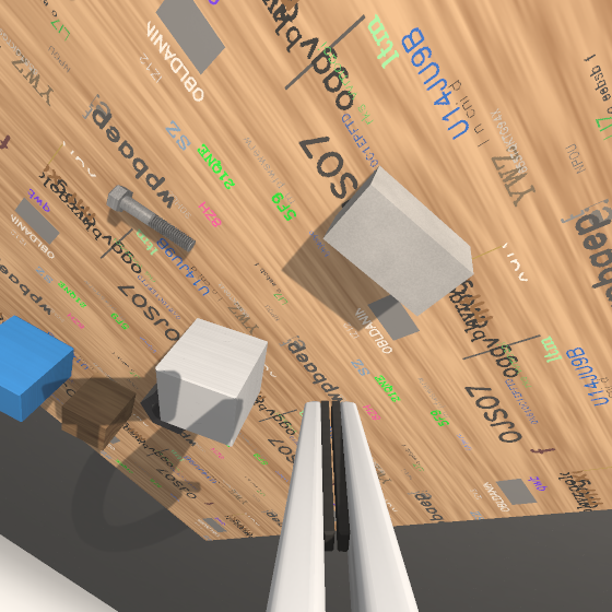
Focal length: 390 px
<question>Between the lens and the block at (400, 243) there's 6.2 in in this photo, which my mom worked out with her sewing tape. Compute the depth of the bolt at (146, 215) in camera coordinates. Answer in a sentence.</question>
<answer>The bolt at (146, 215) sits 8.1 in from the camera.</answer>
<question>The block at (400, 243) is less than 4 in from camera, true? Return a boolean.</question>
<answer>False</answer>
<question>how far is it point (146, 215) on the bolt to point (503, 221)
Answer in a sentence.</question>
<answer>Between point (146, 215) on the bolt and point (503, 221), the distance is 6.9 in.</answer>
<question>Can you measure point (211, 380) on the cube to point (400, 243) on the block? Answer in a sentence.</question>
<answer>The 3D distance between point (211, 380) on the cube and point (400, 243) on the block comes to 5 in.</answer>
